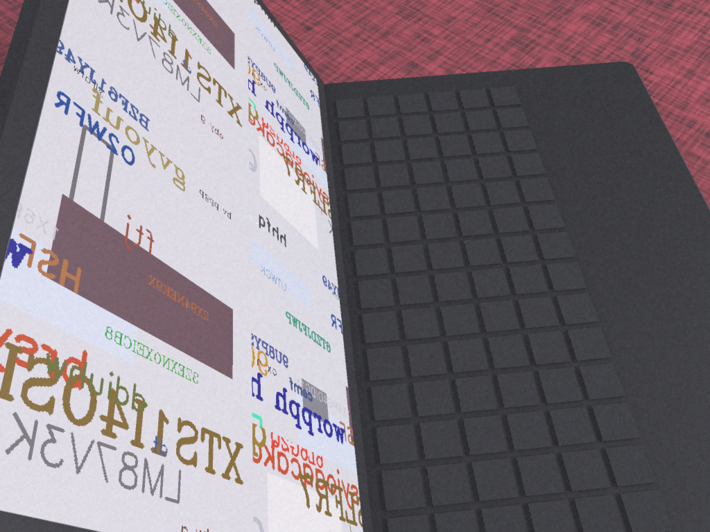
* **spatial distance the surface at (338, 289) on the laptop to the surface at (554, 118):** 18 centimeters.
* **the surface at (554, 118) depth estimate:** 39 centimeters.
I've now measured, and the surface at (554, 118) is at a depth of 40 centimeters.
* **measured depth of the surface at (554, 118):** 40 centimeters.
